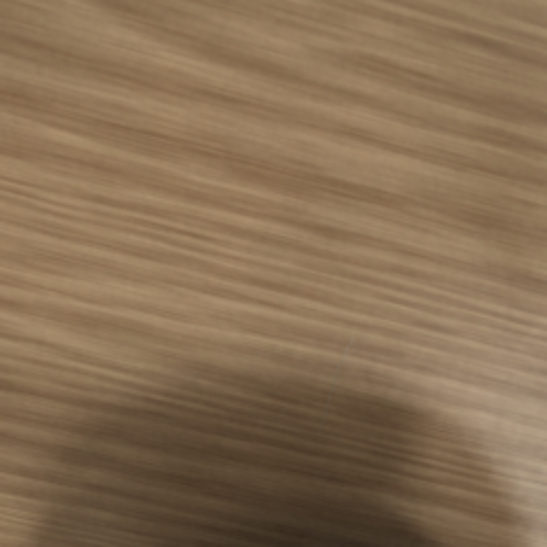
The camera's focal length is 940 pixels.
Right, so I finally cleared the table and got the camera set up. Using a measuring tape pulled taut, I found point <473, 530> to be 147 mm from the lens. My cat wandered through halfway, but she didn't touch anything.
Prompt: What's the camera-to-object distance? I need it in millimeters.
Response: 147 mm

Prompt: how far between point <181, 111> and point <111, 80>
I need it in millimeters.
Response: about 9 mm

